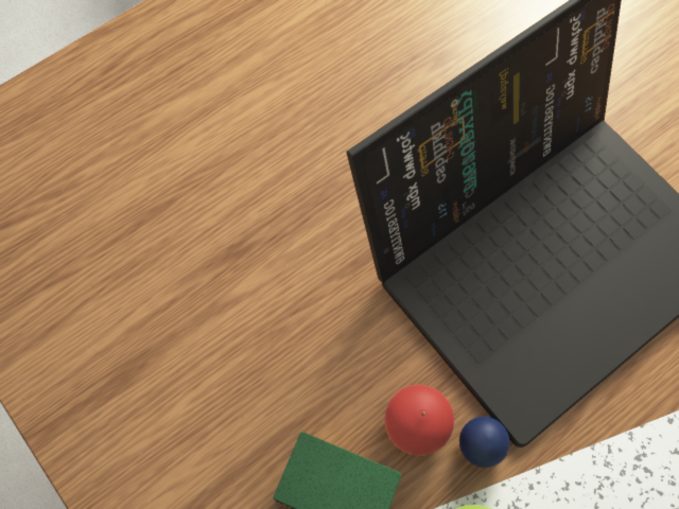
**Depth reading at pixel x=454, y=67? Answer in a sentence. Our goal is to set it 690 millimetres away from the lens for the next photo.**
The distance between the lens and pixel x=454, y=67 is 858 millimetres.

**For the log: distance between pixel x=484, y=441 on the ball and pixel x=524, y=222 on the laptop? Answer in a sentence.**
Pixel x=484, y=441 on the ball and pixel x=524, y=222 on the laptop are 233 millimetres apart.

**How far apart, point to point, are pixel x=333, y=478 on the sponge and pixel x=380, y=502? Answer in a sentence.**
From pixel x=333, y=478 on the sponge to pixel x=380, y=502 it is 44 millimetres.

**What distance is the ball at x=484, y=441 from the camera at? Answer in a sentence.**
The range from the camera to the ball at x=484, y=441 is 666 millimetres.

